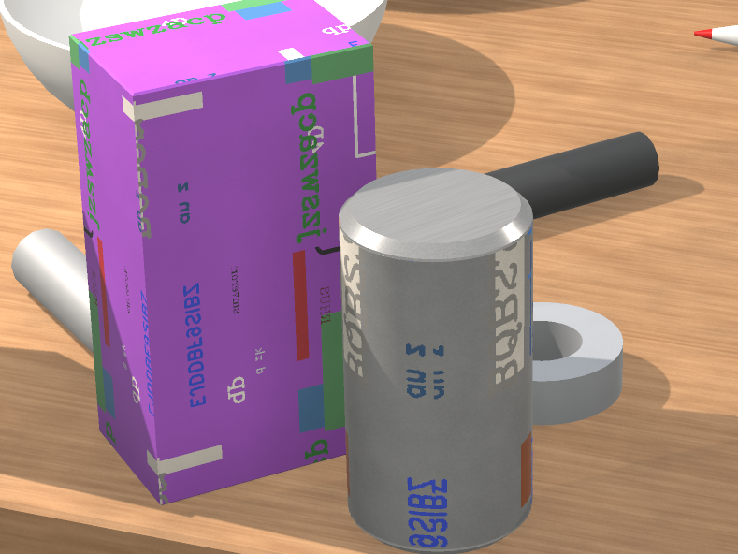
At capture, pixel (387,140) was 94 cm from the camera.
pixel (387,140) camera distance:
94 cm
